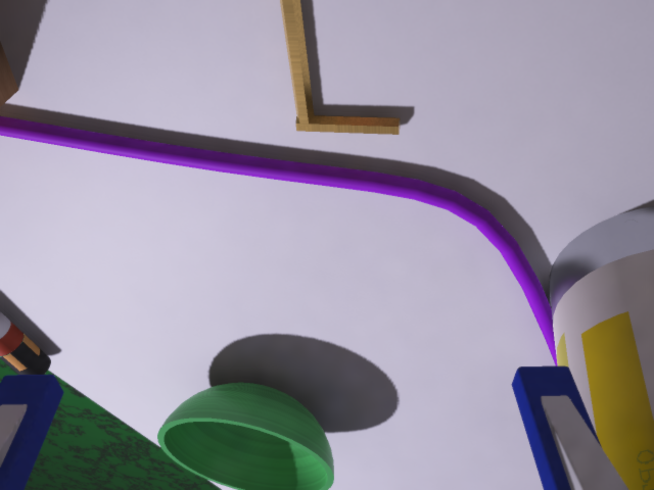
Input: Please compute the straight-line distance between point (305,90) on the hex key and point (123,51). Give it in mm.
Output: I get 48 mm.
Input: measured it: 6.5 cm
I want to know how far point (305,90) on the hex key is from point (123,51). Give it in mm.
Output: 65 mm, going by the figure you gave.
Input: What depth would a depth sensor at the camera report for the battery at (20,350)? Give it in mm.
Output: It's 342 mm away.
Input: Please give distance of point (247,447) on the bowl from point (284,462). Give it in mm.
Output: I get 28 mm.
